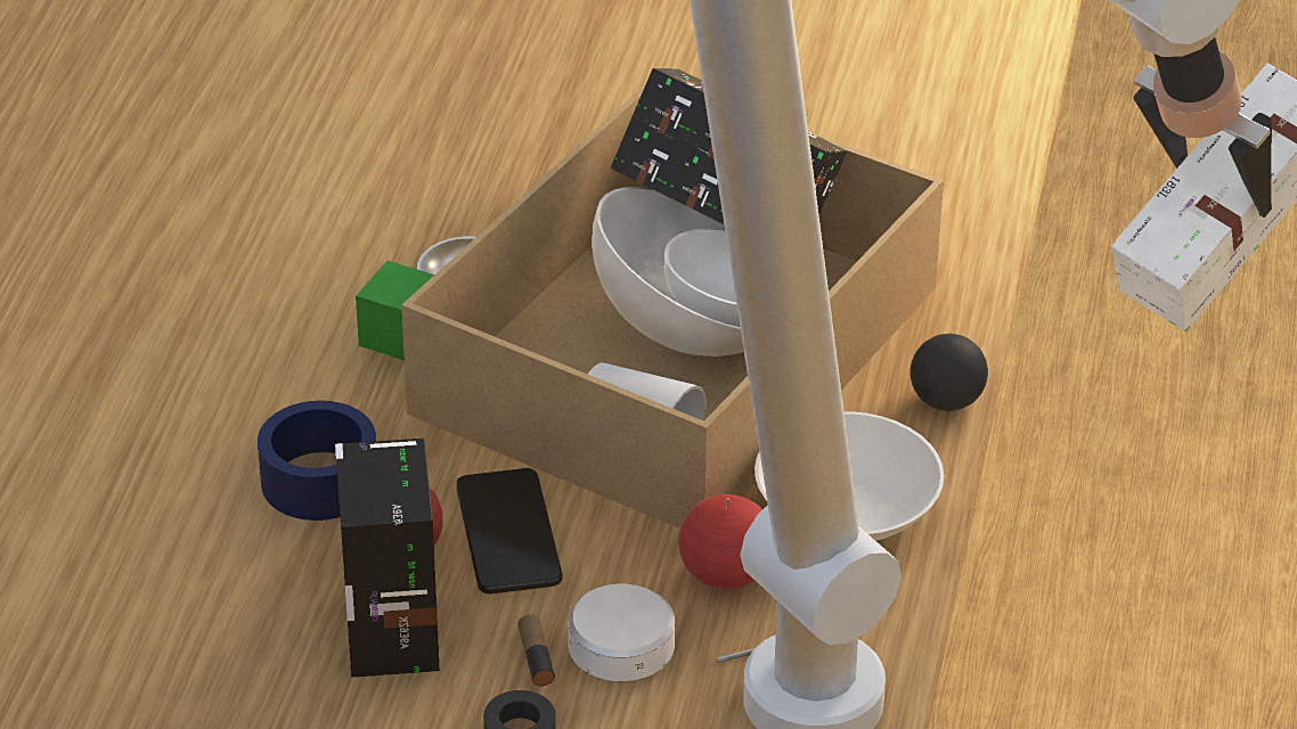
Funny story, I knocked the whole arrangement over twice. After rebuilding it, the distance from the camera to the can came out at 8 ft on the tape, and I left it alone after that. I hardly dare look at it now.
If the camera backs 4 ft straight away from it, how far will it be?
12 ft.
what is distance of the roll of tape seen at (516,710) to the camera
8 ft.
